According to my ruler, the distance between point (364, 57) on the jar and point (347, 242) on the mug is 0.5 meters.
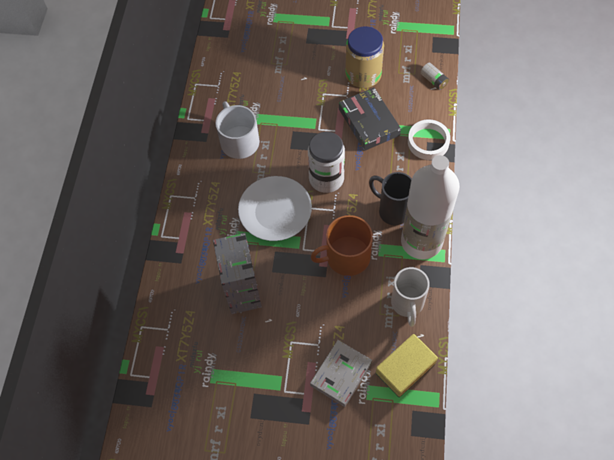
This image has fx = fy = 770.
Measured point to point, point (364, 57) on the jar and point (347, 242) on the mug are 0.5 meters apart.
